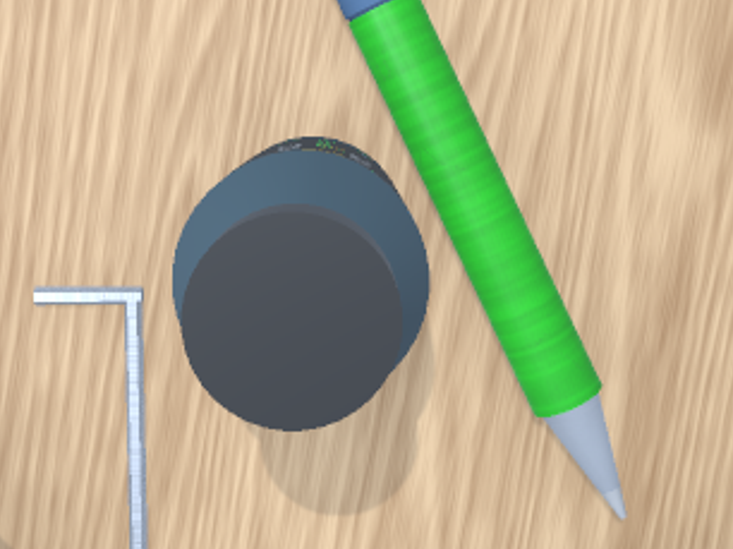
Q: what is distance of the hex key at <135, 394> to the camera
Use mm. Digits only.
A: 282
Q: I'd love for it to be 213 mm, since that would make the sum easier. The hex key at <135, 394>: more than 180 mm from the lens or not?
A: Yep.
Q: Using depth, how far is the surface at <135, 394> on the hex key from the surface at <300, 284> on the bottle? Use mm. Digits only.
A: 127
